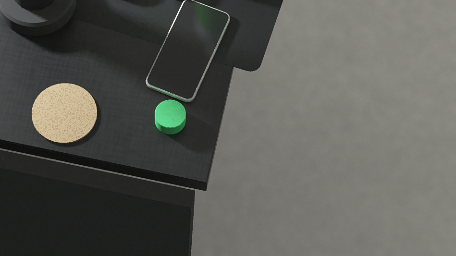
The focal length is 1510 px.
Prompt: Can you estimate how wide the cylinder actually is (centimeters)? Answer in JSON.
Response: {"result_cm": 4}

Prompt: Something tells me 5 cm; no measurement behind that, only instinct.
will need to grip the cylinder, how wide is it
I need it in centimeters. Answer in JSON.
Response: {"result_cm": 4}

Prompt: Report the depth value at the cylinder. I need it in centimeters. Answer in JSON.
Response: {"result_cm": 205}

